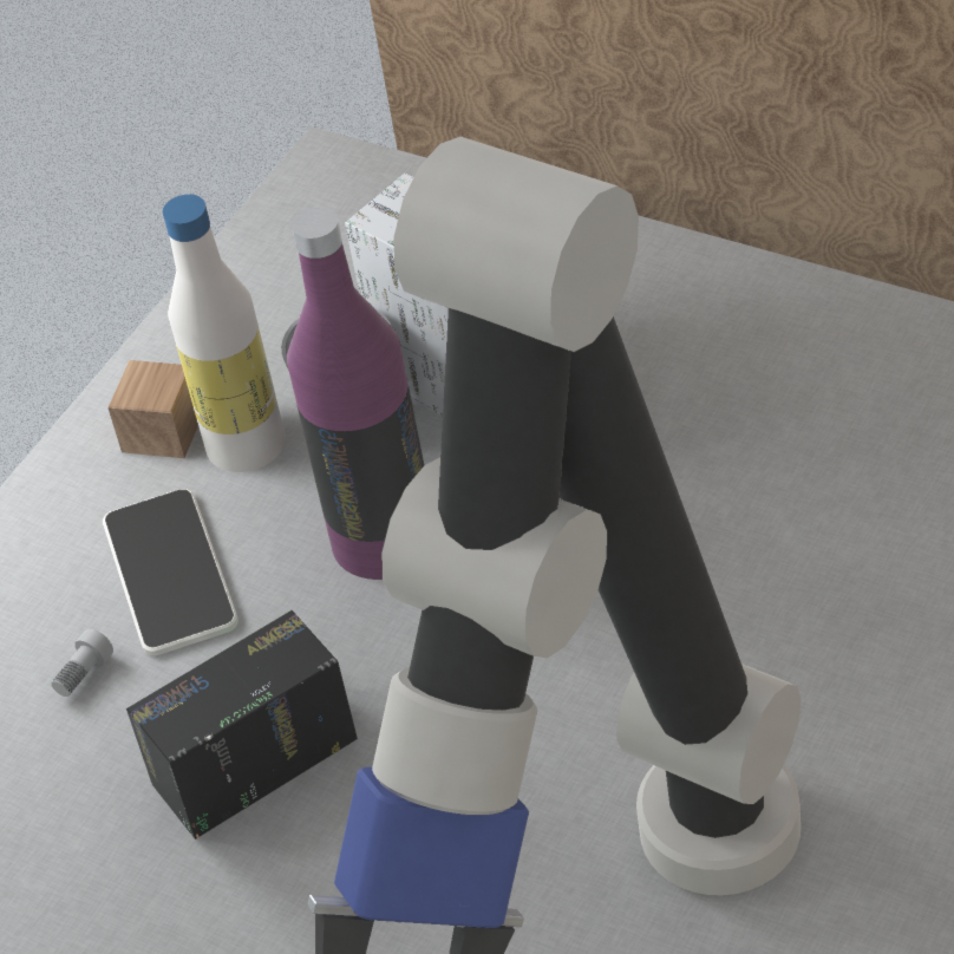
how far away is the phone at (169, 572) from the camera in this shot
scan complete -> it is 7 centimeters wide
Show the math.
Actual size ≈ 7.0 cm (from the question)
Opposite edges: (123, 586), (215, 556)
Size in the image = √((215 − 123)² + (586 − 556)²) = 97 px
Focal length ≈ 2750 px
Distance = focal length × actual size ÷ size in the image = 2750 × 7.0 ÷ 97 = 198.5 cm
